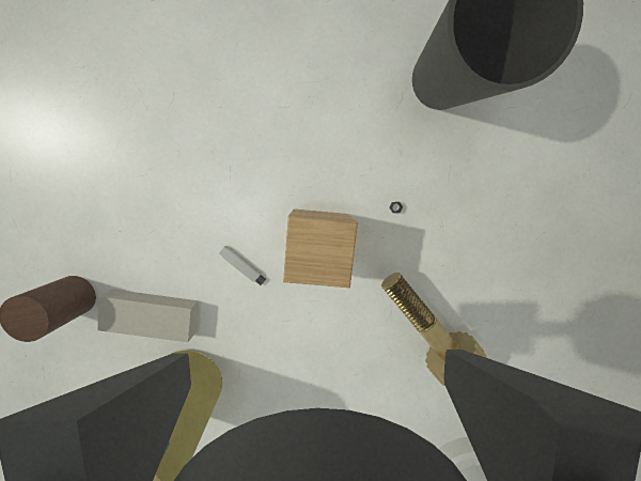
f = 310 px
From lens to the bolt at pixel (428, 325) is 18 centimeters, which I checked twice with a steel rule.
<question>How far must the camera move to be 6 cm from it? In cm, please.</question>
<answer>It works out to 12 cm.</answer>
